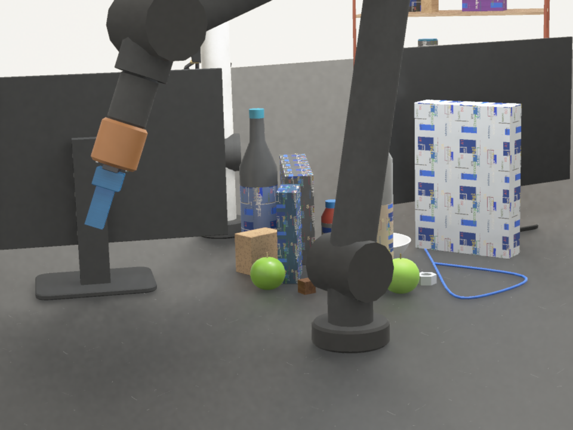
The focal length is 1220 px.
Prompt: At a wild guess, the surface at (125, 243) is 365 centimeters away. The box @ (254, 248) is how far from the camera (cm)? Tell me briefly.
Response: Close to 232 centimeters.

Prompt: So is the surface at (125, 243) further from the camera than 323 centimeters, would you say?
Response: no

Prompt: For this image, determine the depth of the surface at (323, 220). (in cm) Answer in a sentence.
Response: It's roughly 249 centimeters from the lens.

